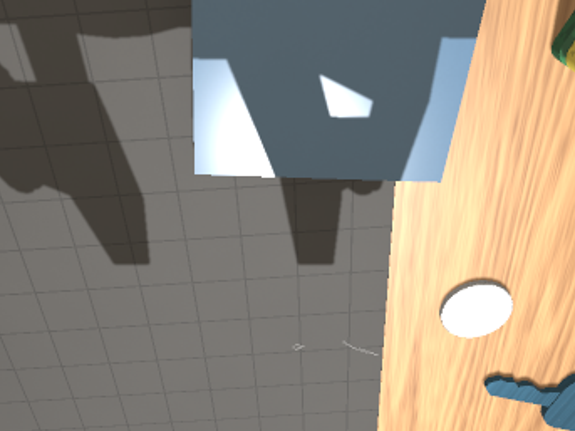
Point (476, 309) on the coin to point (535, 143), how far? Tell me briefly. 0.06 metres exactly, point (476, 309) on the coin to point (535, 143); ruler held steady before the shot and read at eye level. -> 0.06 metres
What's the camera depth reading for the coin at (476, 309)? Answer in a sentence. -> It's 0.198 metres away.
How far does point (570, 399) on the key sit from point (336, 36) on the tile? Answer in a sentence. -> I get 0.169 metres.
